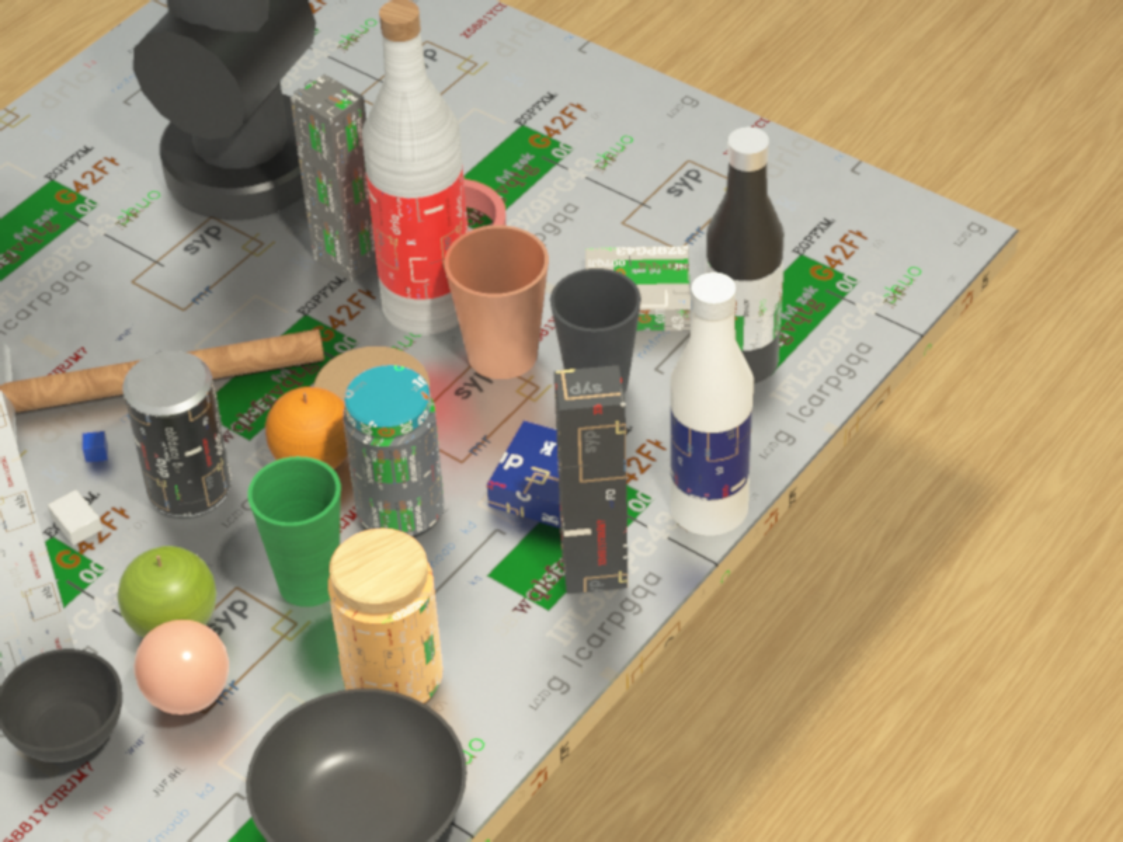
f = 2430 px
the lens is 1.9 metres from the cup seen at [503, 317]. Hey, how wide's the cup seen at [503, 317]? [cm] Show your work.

Distance from the camera = 190.0 cm (your figure)
Edge pixels: (454, 302), (543, 302)
Size in pixels = 543 - 454 = 89 px
Real size = distance from the camera * size in pixels / focal length = 190.0 * 89 / 2430 = 7.0 cm
